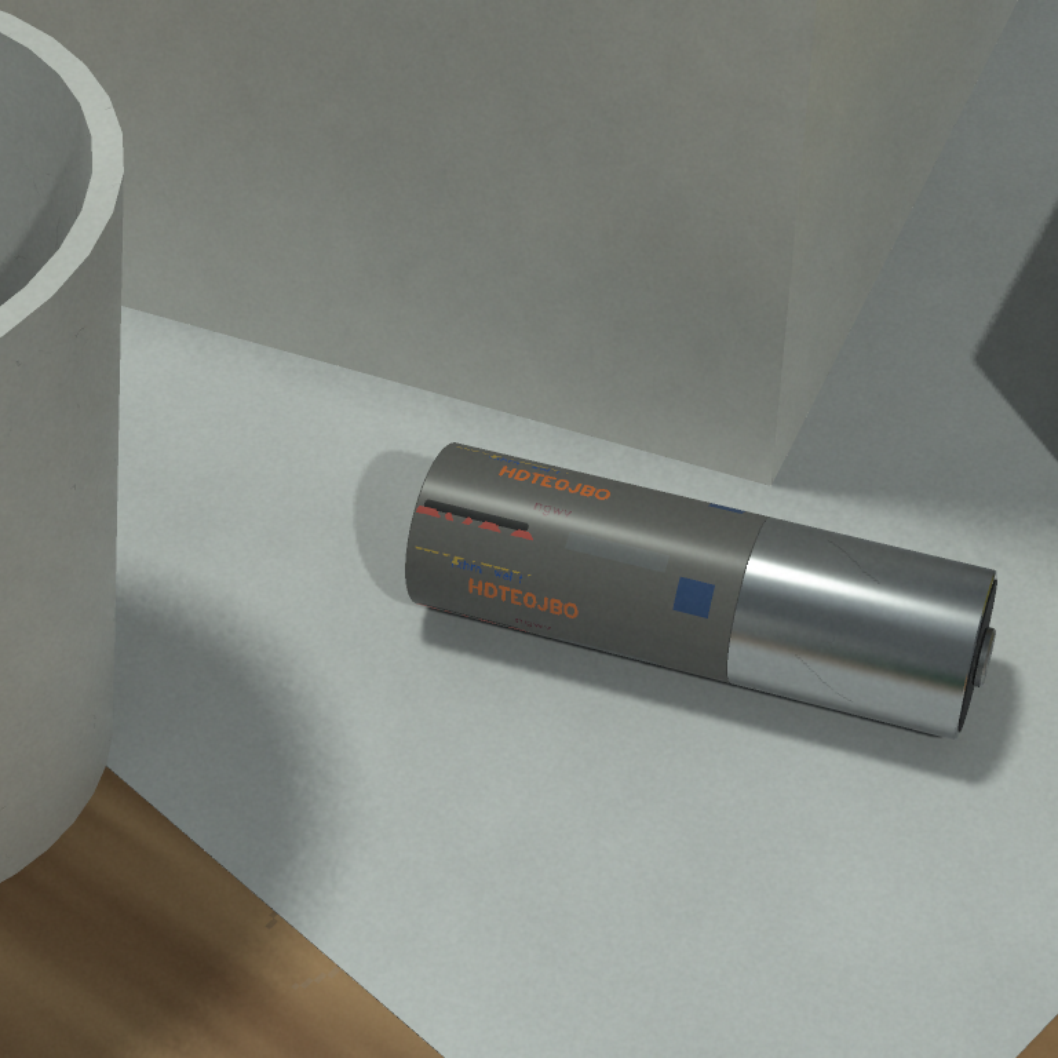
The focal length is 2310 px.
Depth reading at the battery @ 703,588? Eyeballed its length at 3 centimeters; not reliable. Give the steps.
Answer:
Physical size: about 7.1 cm
Opposite edges: (414, 515), (989, 658)
Size in pixels = sqrt((989 - 414)^2 + (658 - 515)^2) = 593 px
Depth = focal length * physical size / size in pixels = 2310 * 7.1 / 593 = 27.7 cm
